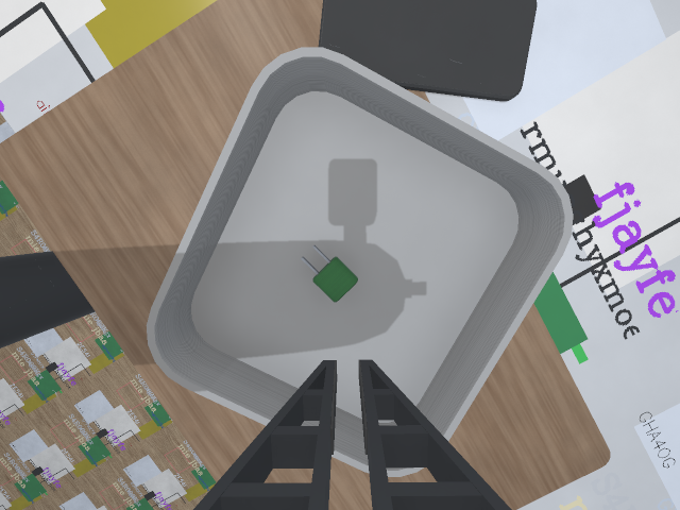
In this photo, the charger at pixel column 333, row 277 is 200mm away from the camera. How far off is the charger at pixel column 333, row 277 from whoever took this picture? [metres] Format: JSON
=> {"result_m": 0.2}
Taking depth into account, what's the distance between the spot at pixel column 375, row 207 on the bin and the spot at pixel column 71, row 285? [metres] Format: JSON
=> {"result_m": 0.321}
